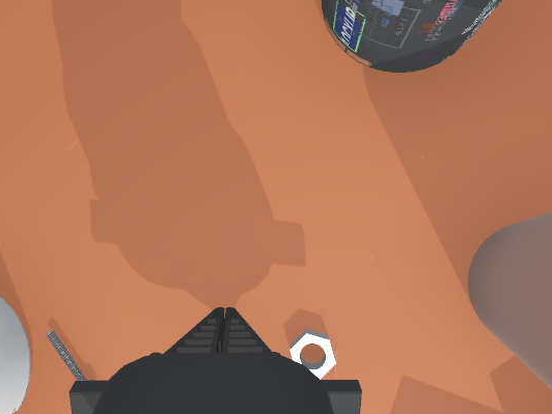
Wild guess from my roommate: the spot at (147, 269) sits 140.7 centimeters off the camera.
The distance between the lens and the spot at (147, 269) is 18.9 centimeters.
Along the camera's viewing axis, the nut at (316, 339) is 17.5 centimeters out.
